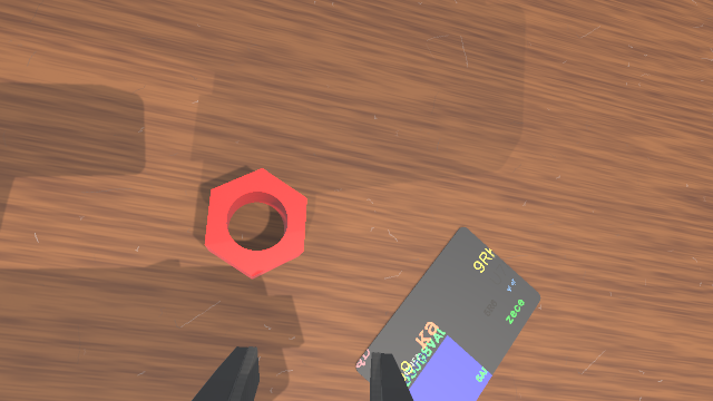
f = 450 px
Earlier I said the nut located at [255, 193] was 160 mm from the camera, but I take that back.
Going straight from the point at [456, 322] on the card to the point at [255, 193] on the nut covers 110 mm.
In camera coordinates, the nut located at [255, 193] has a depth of 188 mm.
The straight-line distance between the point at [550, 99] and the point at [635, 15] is 94 mm.
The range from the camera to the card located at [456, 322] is 213 mm.
